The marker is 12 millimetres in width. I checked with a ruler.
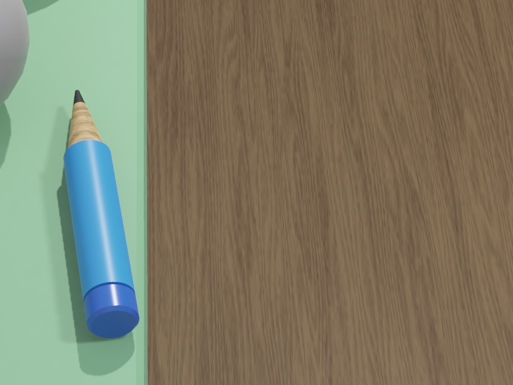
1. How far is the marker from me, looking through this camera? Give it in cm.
33.8 cm
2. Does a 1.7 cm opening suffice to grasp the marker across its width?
yes
